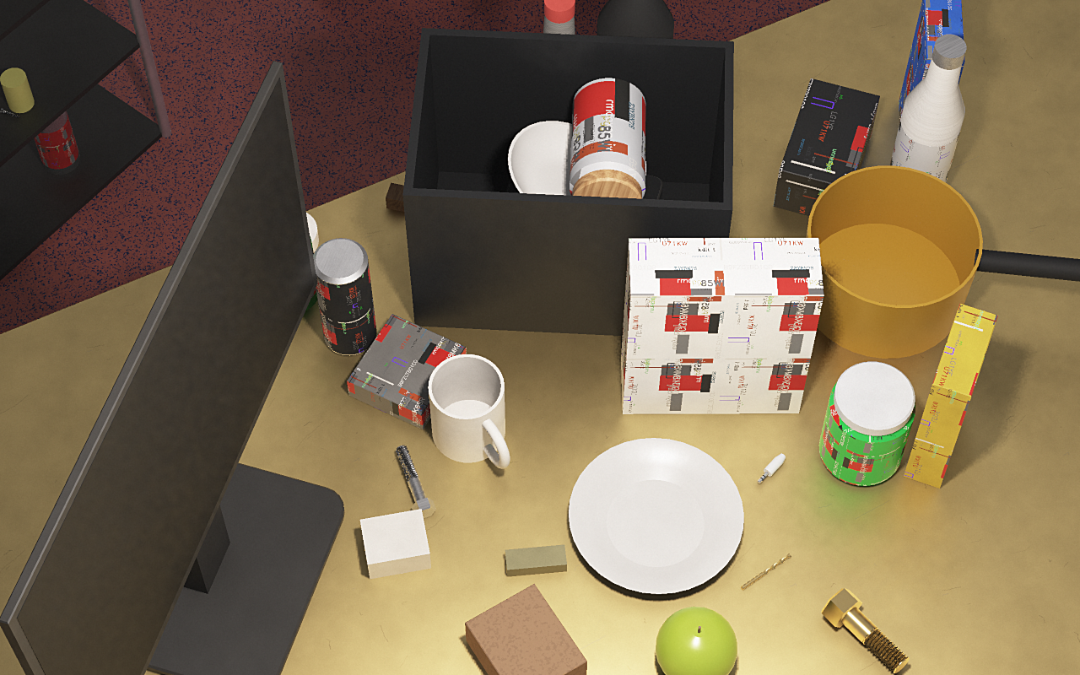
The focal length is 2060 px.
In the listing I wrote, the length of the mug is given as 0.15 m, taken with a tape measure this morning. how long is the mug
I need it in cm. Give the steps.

Actual size ≈ 15.0 cm (from the question)
Answer: 15.0 cm
